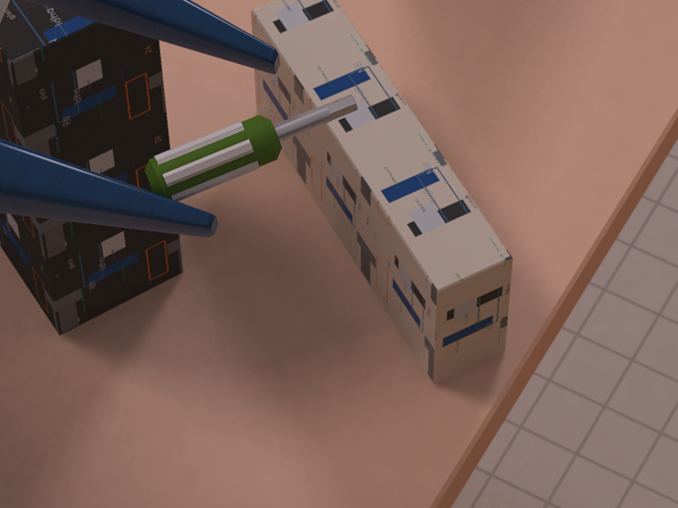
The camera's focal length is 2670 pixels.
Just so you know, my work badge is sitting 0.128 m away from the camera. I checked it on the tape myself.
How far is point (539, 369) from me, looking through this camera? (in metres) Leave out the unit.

2.085

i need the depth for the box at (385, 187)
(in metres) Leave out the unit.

1.206

